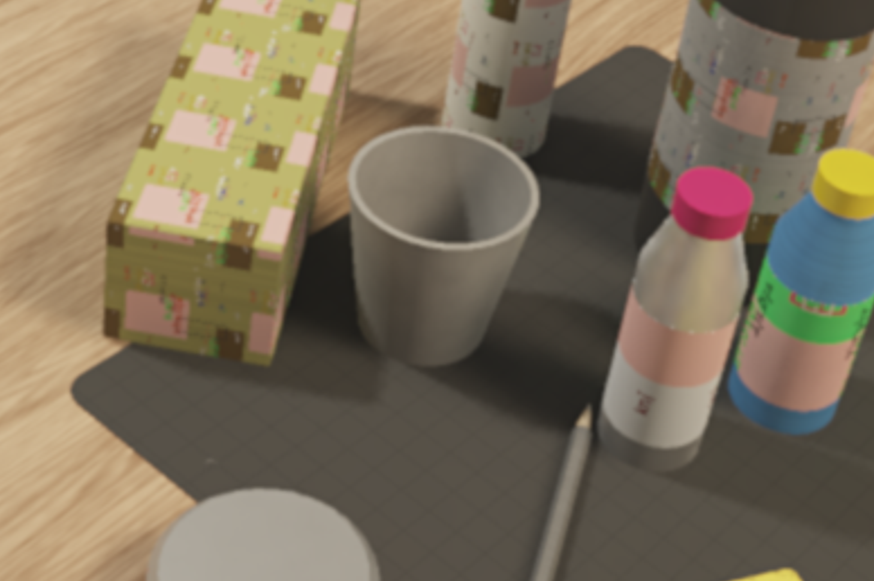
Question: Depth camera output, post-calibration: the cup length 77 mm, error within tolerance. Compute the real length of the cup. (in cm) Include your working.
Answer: Physical span = 7.7 cm (given)
No estimate is needed, so the answer is 7.7 cm.
